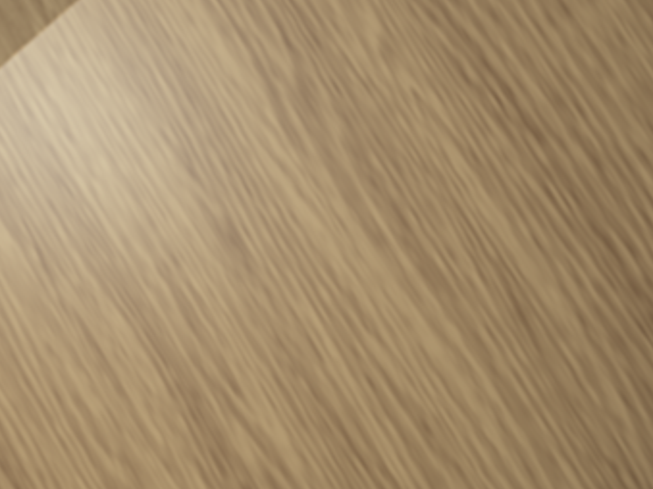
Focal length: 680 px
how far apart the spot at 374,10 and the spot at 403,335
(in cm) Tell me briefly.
Roughly 14.5 centimetres.
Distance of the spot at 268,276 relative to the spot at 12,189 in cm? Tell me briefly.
Straight line: 14.5 centimetres.
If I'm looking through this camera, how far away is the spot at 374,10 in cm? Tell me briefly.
32.1 centimetres from the camera.
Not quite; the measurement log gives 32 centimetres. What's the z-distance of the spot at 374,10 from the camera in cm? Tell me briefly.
32 centimetres.
